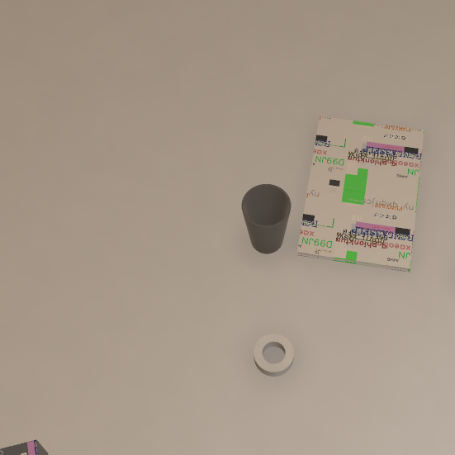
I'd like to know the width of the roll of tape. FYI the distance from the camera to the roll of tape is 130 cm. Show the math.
Depth = 130.0 cm (given)
Endpoints: (253, 355), (293, 355)
Size in the image = 293 - 253 = 40 px
Focal length ≈ 940 px
Physical size = depth · size in the image / focal length = 130.0 · 40 / 940 = 5.5 cm
